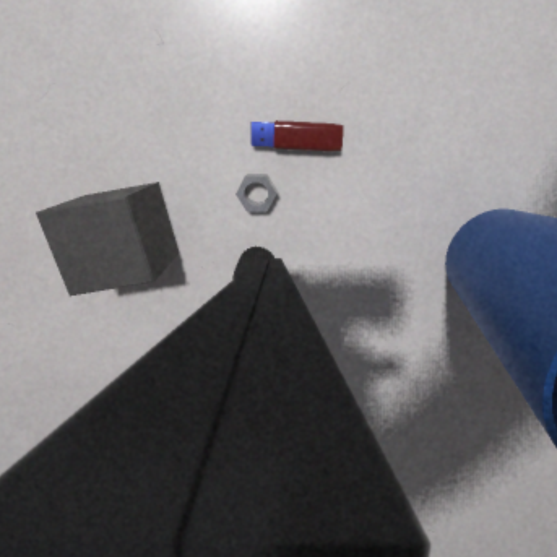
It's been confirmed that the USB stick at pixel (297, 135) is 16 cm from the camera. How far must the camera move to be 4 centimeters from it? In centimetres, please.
12 centimeters
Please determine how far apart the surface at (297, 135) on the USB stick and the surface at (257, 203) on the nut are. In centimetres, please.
3.9 centimeters
